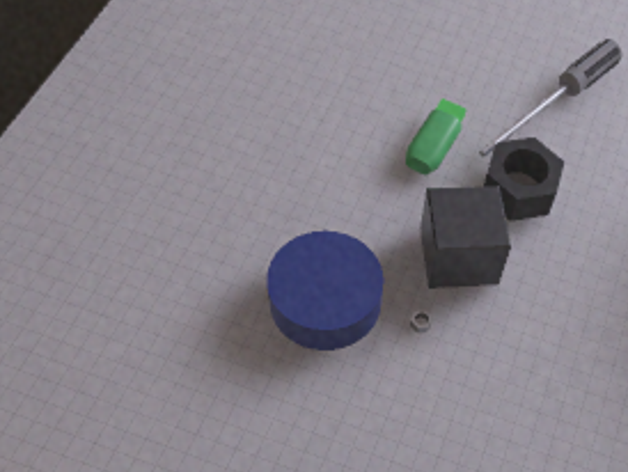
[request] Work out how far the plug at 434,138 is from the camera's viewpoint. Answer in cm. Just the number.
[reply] 46.2
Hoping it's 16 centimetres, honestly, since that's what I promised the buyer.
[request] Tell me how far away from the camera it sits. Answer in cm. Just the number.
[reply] 46.2
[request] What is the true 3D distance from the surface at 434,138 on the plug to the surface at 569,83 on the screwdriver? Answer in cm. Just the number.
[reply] 9.5
